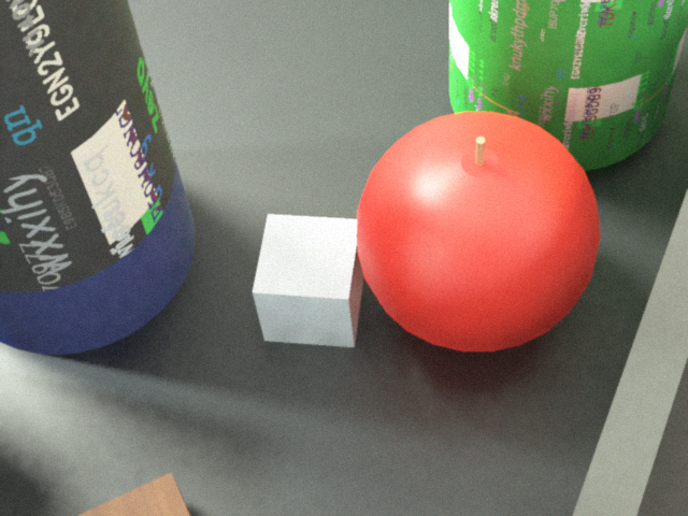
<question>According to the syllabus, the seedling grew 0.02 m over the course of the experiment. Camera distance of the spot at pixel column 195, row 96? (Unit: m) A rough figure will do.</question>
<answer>0.46 m</answer>
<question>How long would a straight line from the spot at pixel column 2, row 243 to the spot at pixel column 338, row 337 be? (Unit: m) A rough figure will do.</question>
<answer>0.11 m</answer>
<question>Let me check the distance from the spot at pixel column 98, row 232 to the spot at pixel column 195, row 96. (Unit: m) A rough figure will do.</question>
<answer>0.12 m</answer>
